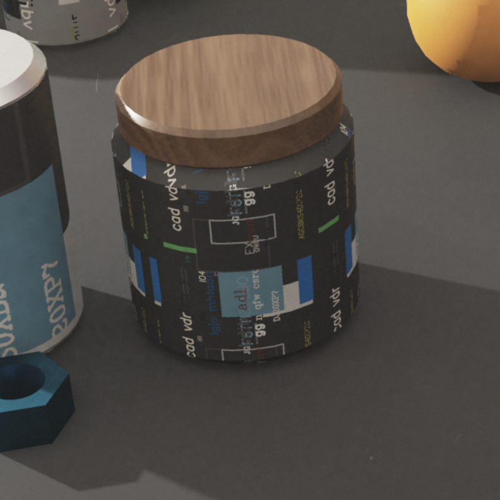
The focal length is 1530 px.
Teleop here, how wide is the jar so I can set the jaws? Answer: roughly 8.4 cm
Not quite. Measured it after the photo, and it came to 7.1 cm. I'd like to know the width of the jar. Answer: 7.1 cm
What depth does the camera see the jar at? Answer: roughly 43.2 cm
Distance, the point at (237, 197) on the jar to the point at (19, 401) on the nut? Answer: roughly 8.6 cm
